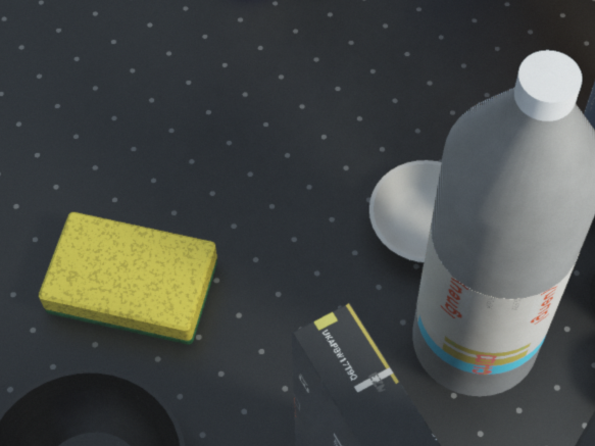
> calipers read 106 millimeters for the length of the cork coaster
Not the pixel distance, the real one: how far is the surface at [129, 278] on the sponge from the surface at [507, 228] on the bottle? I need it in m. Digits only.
0.316
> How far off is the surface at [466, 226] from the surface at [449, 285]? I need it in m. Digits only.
0.076
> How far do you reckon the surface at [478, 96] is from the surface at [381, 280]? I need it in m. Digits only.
0.175
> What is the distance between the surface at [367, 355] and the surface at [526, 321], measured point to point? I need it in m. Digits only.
0.132
